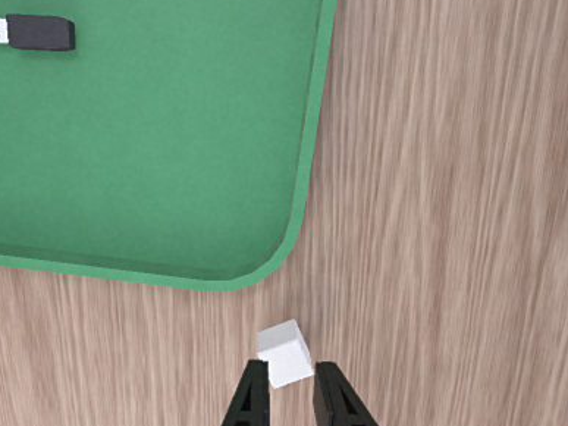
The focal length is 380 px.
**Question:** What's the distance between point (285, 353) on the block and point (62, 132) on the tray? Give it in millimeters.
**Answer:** 184

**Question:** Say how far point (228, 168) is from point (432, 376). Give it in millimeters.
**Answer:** 193

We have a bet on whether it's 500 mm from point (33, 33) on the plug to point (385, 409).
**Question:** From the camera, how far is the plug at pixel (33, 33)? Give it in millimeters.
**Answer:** 192

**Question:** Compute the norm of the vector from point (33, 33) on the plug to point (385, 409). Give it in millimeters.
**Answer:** 315

